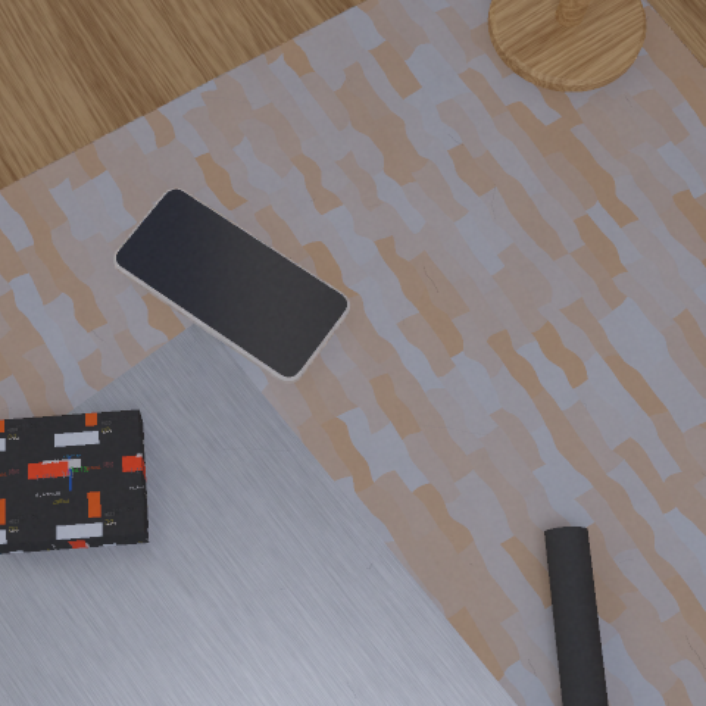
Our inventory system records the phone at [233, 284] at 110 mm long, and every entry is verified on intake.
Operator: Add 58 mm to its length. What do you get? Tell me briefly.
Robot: Going by the figure you gave, it's 168 mm.
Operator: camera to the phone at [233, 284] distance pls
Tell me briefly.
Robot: The camera is 601 mm from the phone at [233, 284].
